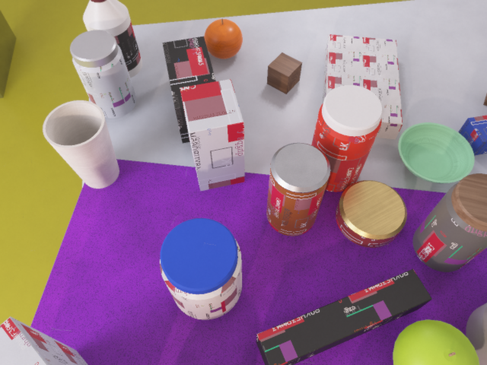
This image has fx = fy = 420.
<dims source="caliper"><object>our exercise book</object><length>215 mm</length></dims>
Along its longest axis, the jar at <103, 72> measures 127 mm.
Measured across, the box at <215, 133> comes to 63 mm.
